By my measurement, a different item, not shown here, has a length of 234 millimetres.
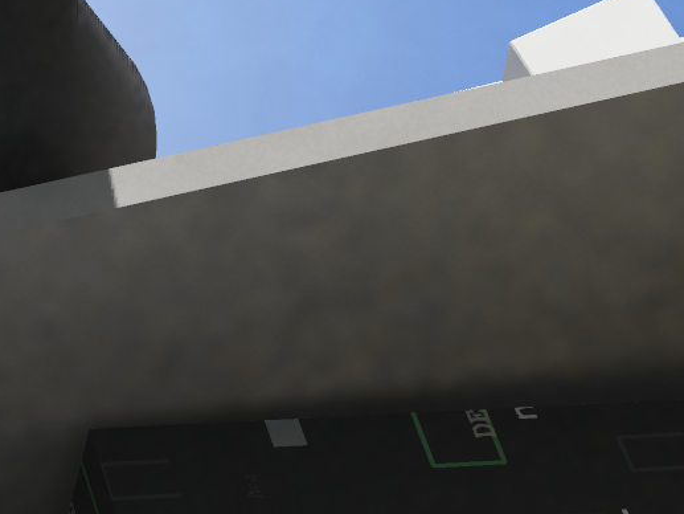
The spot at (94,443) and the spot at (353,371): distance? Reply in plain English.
Straight line: 52 millimetres.
